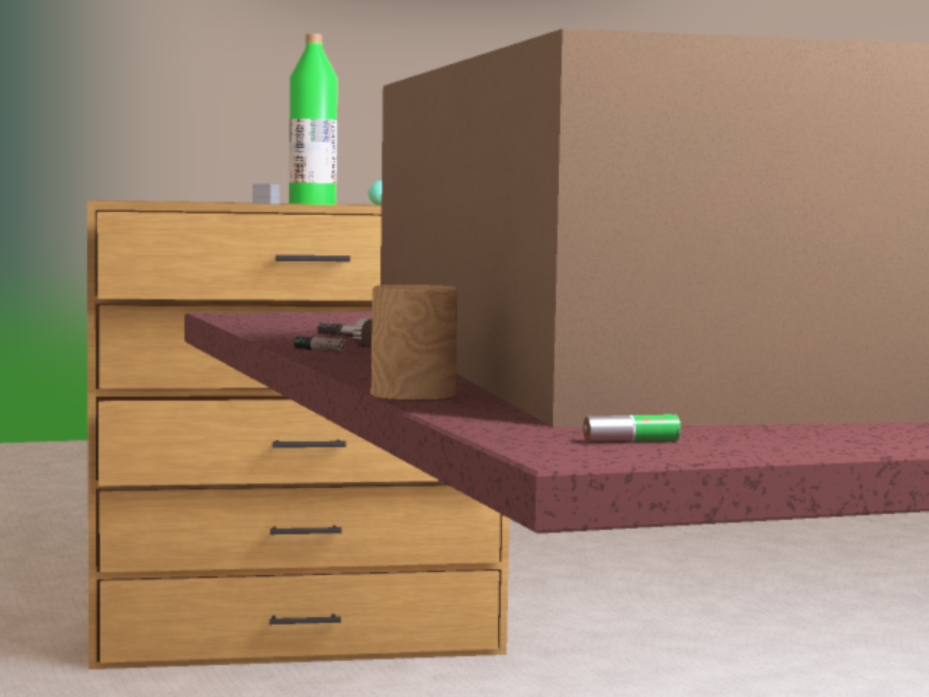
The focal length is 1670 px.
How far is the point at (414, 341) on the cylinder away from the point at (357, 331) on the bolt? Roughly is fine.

Just about 33 cm.

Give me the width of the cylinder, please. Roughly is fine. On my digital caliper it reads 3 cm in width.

The answer is 3 cm.

